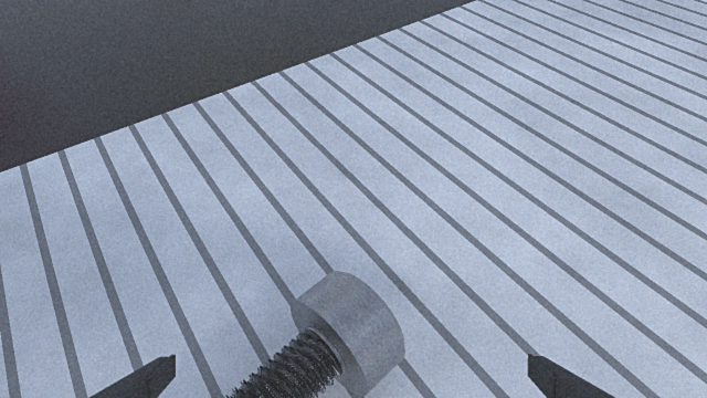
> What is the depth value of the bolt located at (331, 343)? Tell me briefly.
In camera coordinates, the bolt located at (331, 343) has a depth of 15.4 cm.
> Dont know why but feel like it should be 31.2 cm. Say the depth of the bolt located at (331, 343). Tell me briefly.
Measured from the camera, the bolt located at (331, 343) is 15.4 cm away.
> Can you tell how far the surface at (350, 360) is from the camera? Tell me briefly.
The camera sees the surface at (350, 360) at a depth of 15 cm.
